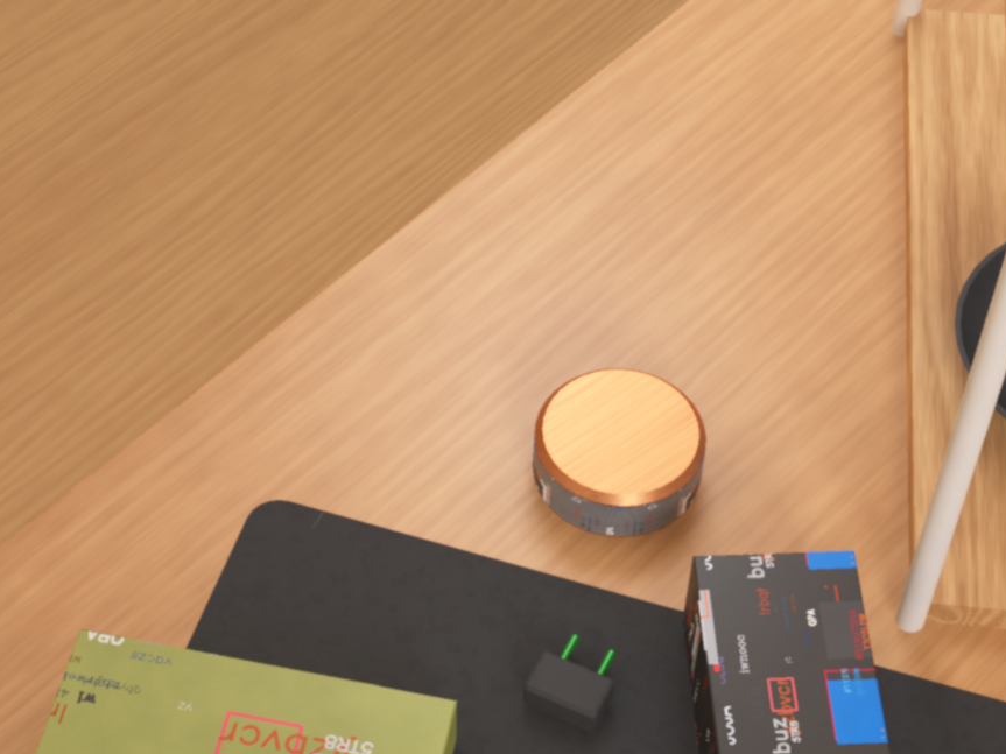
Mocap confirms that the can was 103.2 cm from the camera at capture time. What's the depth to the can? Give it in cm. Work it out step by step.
Distance ≈ 103.2 cm (given)
There's nothing to calculate: the depth is 103.2 cm.
